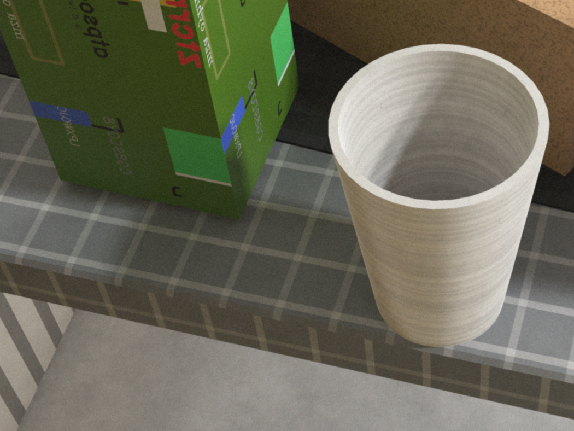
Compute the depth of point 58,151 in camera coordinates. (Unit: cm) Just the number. 47
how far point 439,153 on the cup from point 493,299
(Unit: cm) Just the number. 5
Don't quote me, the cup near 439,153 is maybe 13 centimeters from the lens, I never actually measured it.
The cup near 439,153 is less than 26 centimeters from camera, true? No
